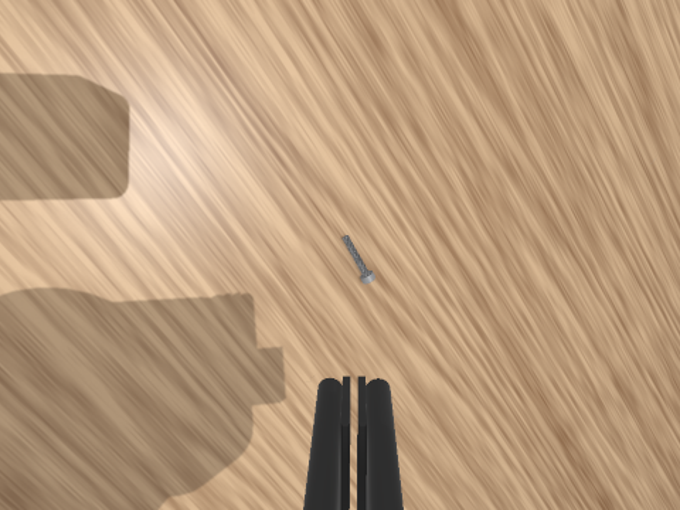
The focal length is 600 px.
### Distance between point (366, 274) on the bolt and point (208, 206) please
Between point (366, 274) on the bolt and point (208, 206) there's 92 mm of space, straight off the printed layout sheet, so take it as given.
The straight-line distance between point (366, 274) on the bolt and point (208, 206) is 92 mm.

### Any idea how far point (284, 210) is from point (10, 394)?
Measured point to point, point (284, 210) and point (10, 394) are 157 mm apart.

